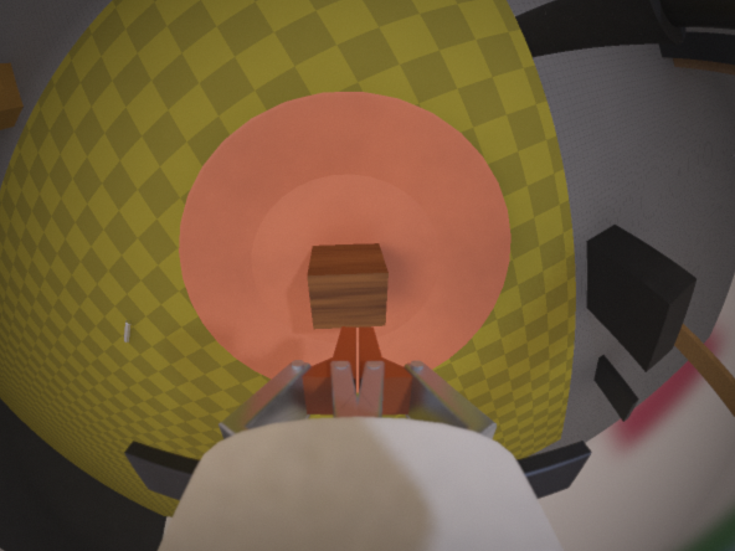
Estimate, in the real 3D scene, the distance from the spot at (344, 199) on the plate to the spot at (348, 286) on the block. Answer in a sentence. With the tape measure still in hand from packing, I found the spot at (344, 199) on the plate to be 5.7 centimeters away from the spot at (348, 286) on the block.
It comes to 5.7 centimeters.
